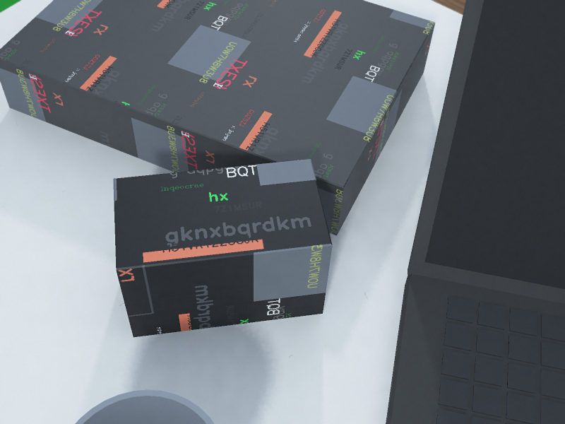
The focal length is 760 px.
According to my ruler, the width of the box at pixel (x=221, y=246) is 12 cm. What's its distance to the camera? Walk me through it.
Physical size = 12.0 cm (given)
Endpoints: (116, 258), (330, 237)
Size in the image = √((330 − 116)² + (258 − 237)²) = 215 px
Distance = focal length × physical size ÷ size in the image = 760 × 12.0 ÷ 215 = 42.4 cm
